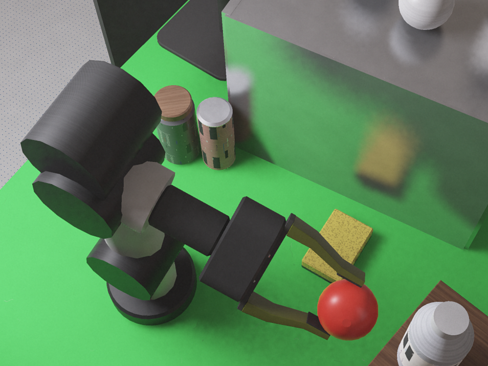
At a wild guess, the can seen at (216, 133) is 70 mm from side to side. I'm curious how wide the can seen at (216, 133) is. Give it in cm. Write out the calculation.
Distance: about 111.7 cm
Opposite edges: (199, 135), (234, 132)
Span in the image = sqrt((234 - 199)^2 + (135 - 132)^2) = 35 px
Focal length: about 750 px
True span = distance * span in the image / focal length = 111.7 * 35 / 750 = 5.2 cm
